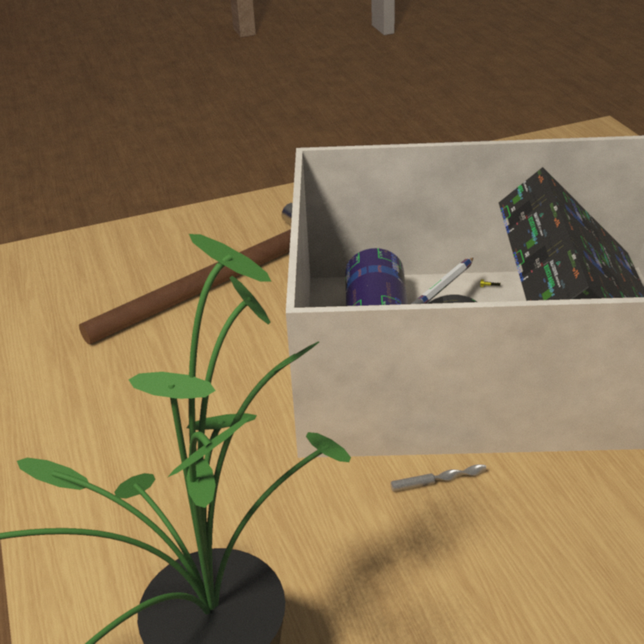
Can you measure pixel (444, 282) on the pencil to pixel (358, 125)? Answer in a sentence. The straight-line distance between pixel (444, 282) on the pencil and pixel (358, 125) is 215 centimeters.
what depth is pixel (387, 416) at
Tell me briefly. The depth of pixel (387, 416) is 84.3 centimeters.
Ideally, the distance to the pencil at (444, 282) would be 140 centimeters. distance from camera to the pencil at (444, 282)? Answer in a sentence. The distance between the lens and the pencil at (444, 282) is 98.9 centimeters.
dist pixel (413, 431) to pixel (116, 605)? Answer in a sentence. The segment joining pixel (413, 431) and pixel (116, 605) has a length of 29.9 centimeters.
